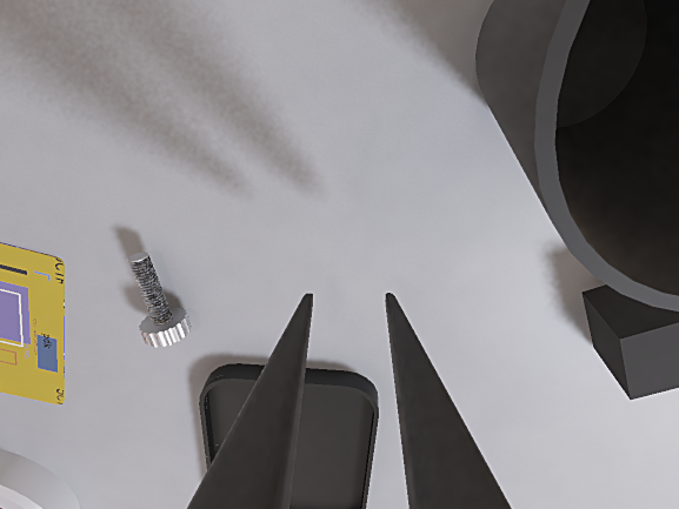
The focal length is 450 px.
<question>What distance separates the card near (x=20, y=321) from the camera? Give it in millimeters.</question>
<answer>~203 mm</answer>
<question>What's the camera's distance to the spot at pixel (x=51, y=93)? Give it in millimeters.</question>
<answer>~158 mm</answer>
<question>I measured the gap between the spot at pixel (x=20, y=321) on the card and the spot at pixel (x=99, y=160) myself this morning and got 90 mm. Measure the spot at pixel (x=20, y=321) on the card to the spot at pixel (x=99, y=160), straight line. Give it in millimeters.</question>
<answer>90 mm</answer>
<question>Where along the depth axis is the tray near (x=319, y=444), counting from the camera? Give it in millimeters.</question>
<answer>~228 mm</answer>
